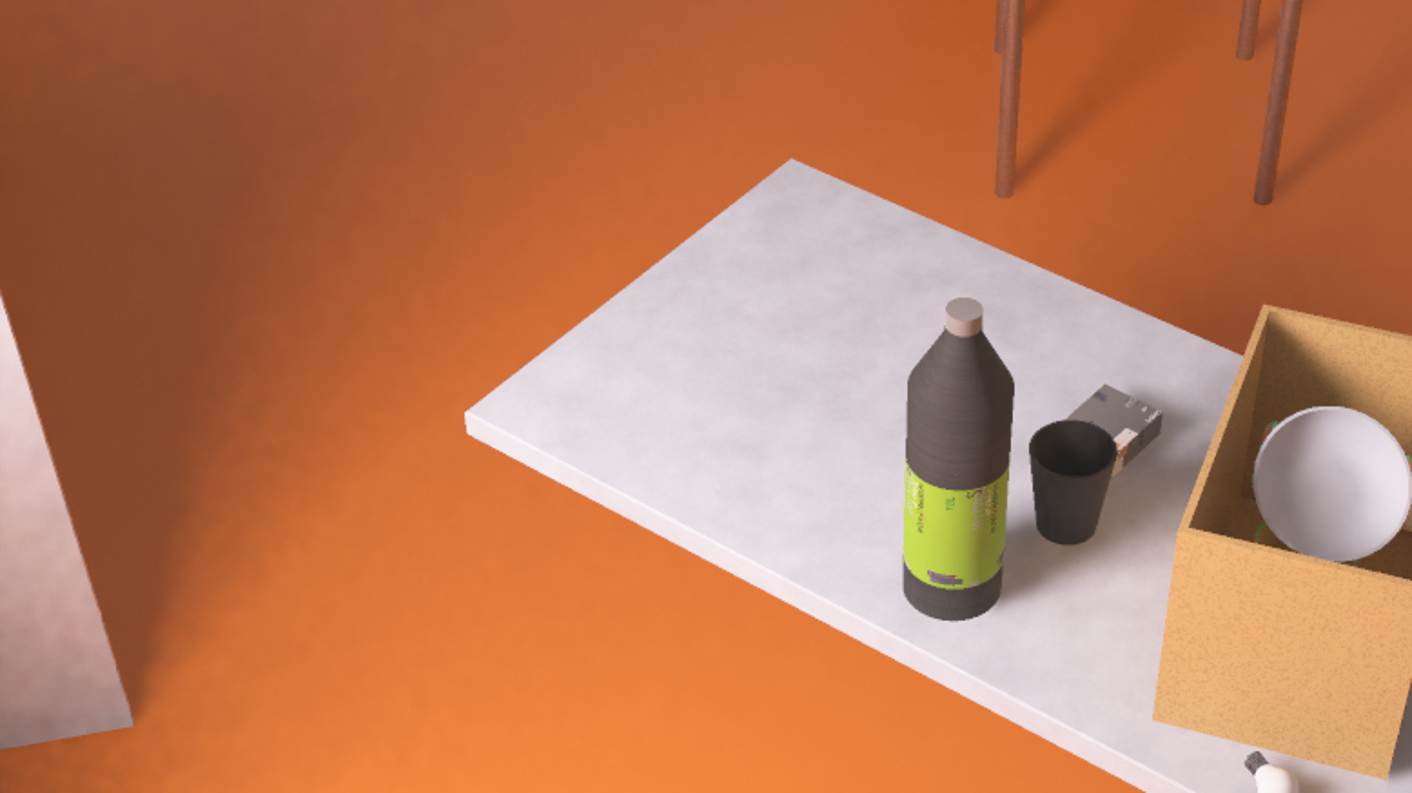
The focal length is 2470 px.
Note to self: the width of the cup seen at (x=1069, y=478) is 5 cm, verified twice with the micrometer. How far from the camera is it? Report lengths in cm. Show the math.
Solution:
True span ≈ 5.0 cm, as given
Endpoints: (1031, 471), (1106, 492)
Span in the image = √((1106 - 1031)² + (492 - 471)²) = 78 px
Depth = focal length × true span / span in the image = 2470 × 5.0 / 78 = 158.3 cm
